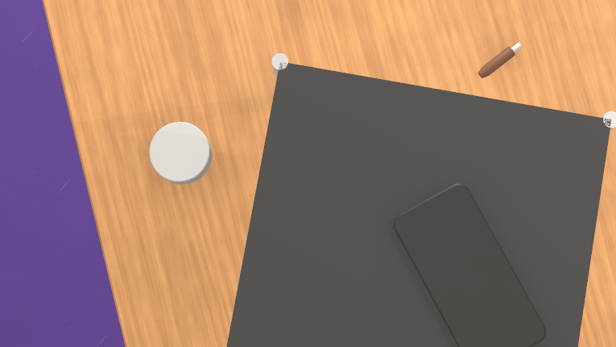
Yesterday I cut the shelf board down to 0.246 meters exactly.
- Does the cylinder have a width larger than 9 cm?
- No.
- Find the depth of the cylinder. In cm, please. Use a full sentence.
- In camera coordinates, the cylinder has a depth of 152 cm.
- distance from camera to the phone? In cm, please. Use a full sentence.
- The phone has a depth from the camera of 129 cm.
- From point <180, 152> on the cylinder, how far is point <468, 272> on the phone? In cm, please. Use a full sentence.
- Measured point to point, point <180, 152> on the cylinder and point <468, 272> on the phone are 36 cm apart.
